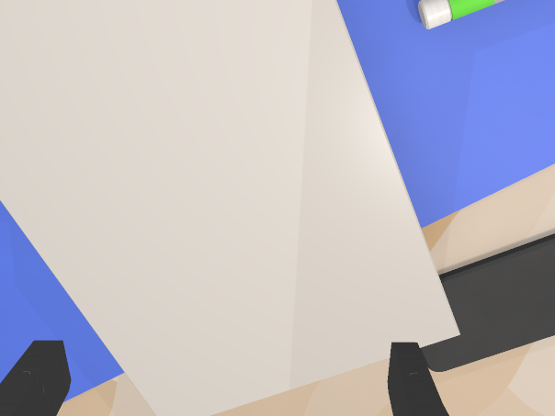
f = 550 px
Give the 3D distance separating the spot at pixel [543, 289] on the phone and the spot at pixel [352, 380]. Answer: 14.6cm.
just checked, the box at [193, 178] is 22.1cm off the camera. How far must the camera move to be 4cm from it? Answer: 18.1cm.
